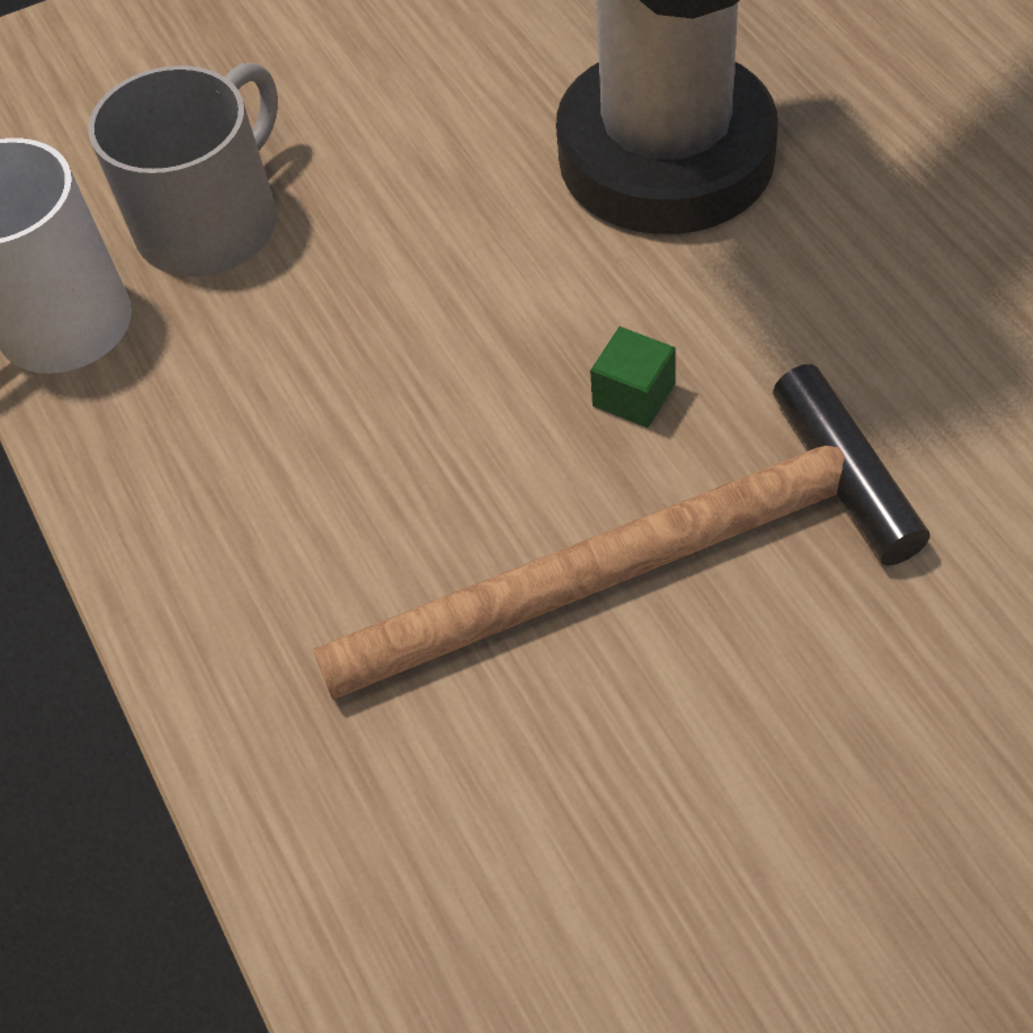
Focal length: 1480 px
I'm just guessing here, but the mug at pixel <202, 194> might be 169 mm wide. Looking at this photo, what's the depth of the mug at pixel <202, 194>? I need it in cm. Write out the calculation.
Actual size: about 8.0 cm
Edges: (105, 174), (263, 168)
Size in pixels = sqrt((263 - 105)^2 + (174 - 168)^2) = 158 px
Distance from the camera = focal length * actual size / size in pixels = 1480 * 8.0 / 158 = 74.9 cm
